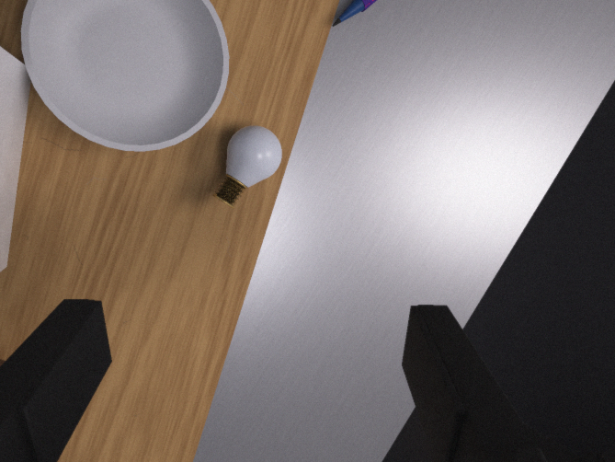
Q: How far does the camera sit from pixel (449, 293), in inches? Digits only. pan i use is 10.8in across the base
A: 12.6
